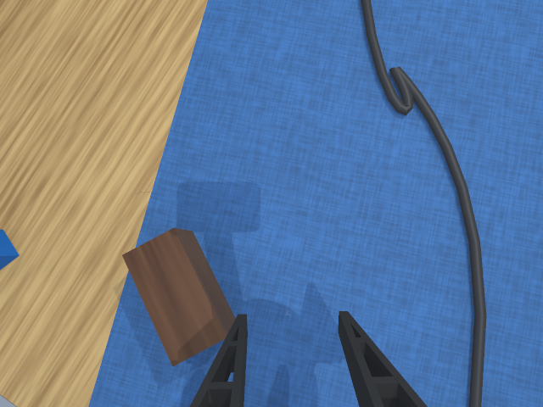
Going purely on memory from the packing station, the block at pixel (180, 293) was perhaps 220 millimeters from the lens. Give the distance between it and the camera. 178 millimeters
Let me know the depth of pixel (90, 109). 232 millimeters
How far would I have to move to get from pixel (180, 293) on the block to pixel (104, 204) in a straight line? 86 millimeters
